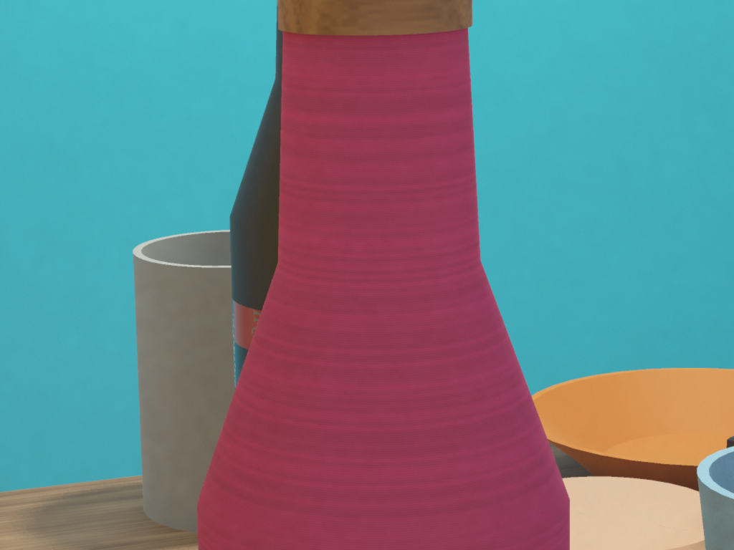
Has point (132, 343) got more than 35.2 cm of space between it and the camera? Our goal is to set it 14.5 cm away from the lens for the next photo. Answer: Yes
